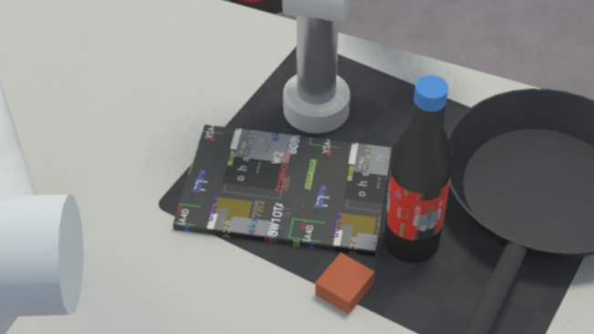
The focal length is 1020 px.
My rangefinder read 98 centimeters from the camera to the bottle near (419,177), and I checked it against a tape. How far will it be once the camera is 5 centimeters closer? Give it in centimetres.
93 centimeters
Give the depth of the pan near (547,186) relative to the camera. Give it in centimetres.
114.9 centimeters
